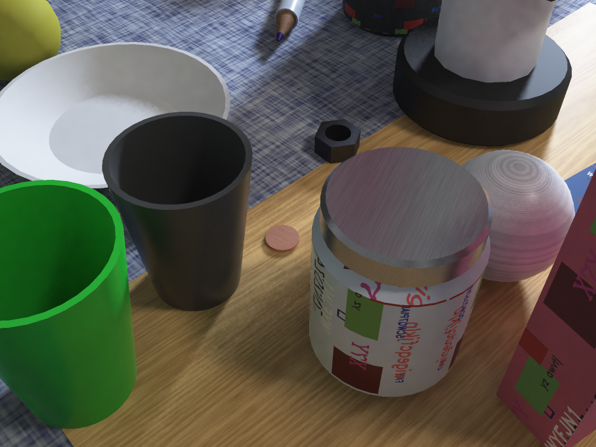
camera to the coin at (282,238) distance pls Depth: 36.9 centimetres.
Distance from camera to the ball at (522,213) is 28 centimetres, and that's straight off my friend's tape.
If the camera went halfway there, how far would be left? That would be 14 centimetres.
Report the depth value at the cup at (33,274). That's 26.7 centimetres.
